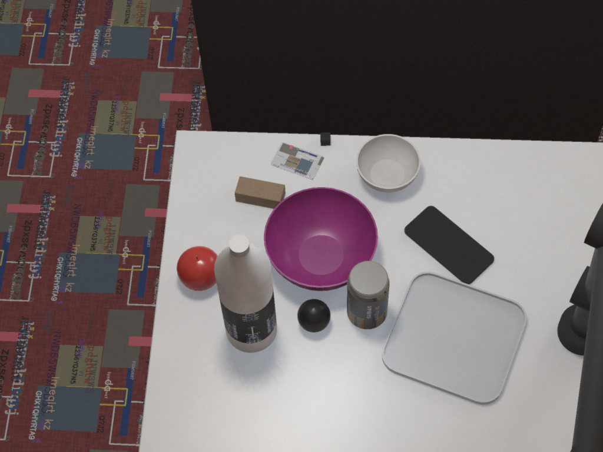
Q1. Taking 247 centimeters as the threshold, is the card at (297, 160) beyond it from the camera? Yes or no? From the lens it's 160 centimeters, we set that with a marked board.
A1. No

